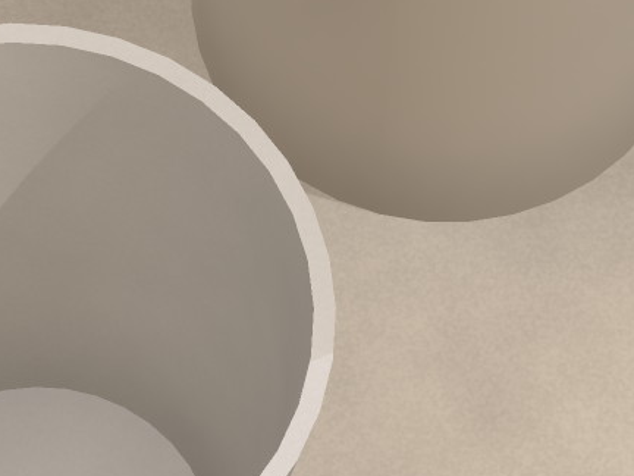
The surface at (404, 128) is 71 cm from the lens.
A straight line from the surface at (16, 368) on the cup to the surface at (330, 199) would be 6 cm long.
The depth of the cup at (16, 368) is 72 cm.
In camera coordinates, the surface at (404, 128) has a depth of 71 cm.
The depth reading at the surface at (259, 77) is 72 cm.
